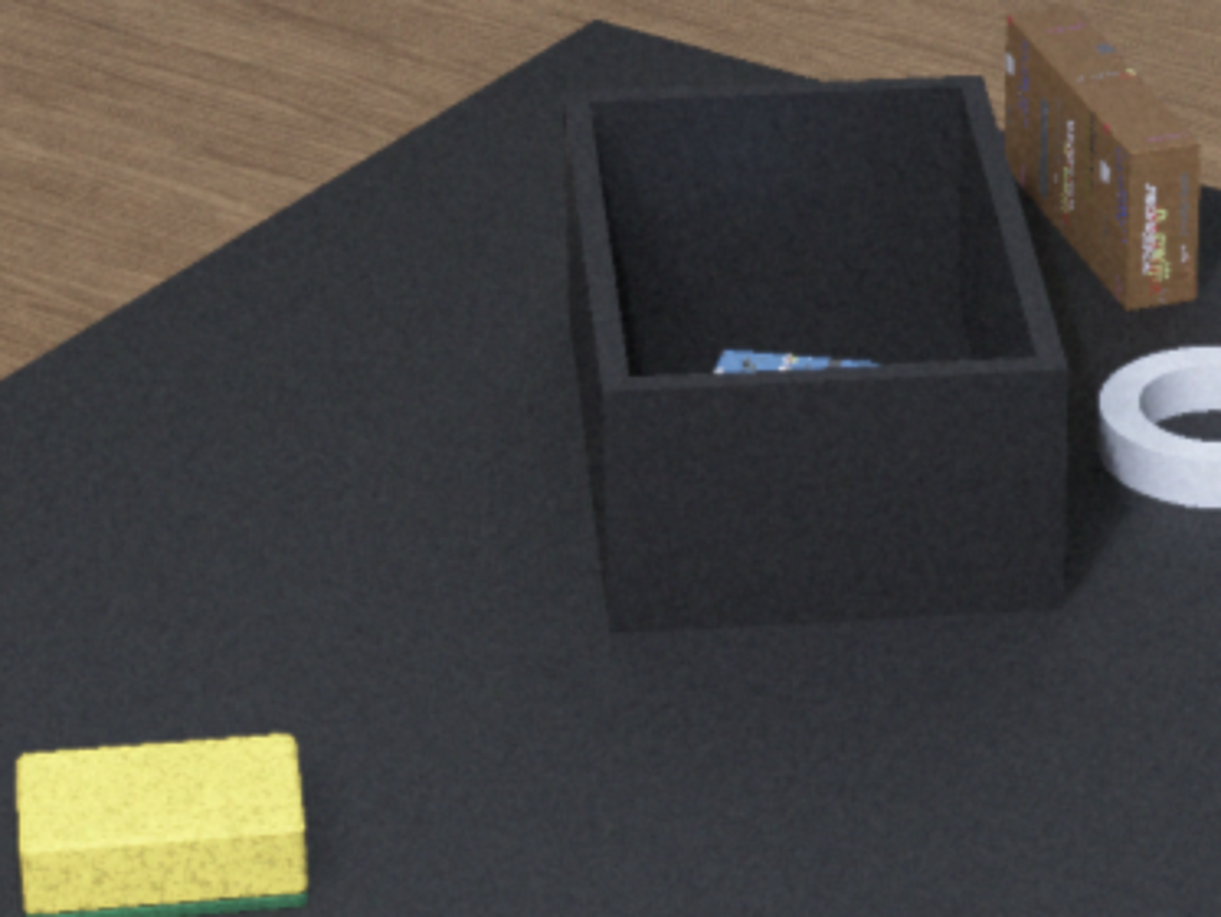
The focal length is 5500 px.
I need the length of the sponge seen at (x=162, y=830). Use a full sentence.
The span of the sponge seen at (x=162, y=830) along its longest direction is 0.4 feet.
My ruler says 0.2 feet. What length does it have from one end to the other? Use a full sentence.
The span of the sponge seen at (x=162, y=830) along its longest direction is 0.2 feet.
